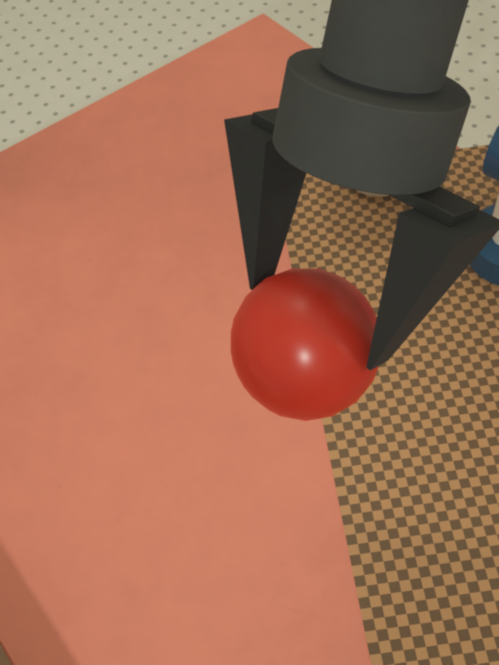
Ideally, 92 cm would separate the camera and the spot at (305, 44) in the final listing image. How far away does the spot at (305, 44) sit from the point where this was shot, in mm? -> 1023 millimetres
